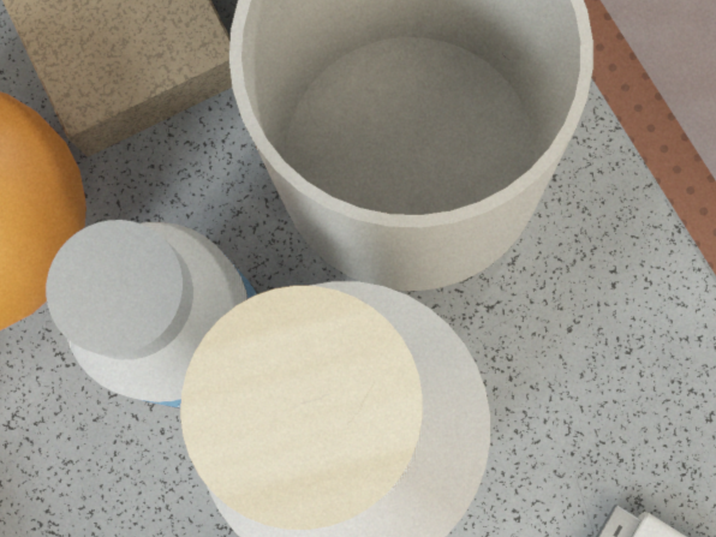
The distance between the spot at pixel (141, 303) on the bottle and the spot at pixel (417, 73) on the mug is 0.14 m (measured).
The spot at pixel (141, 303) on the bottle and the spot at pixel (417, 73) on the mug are 0.14 m apart.
